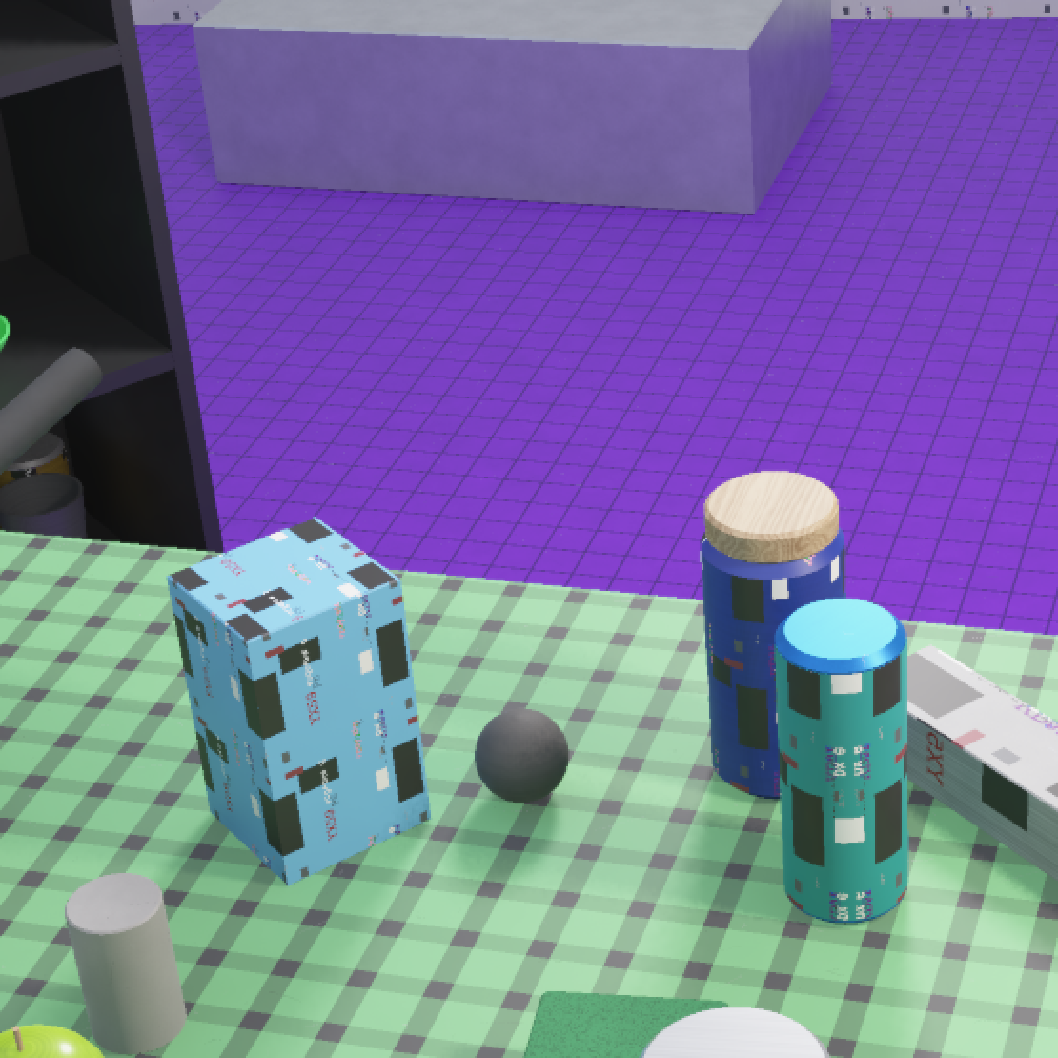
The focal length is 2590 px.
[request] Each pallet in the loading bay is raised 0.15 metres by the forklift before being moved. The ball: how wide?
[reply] 0.042 metres
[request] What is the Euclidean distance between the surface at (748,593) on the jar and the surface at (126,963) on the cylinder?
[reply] 0.301 metres
